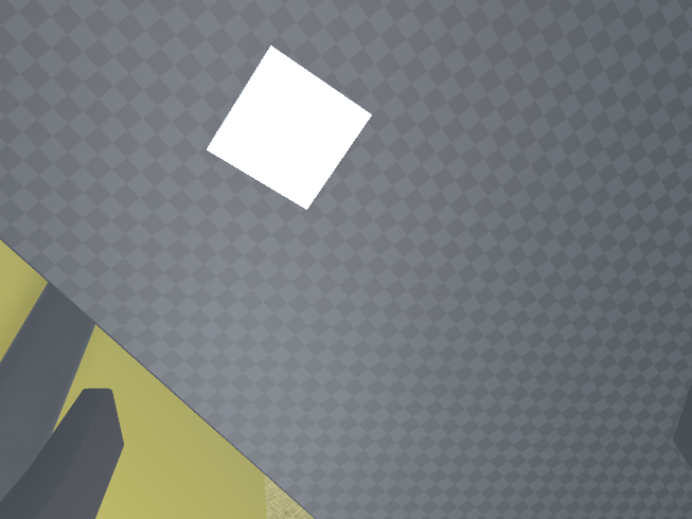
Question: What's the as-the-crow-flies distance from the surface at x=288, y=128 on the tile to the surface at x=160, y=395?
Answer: It comes to 89.4 cm.

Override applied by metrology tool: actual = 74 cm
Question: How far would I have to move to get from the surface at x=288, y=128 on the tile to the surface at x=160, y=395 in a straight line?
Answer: 74 cm, going by the figure you gave.

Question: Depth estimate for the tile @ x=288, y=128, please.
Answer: The depth is 27.7 cm.

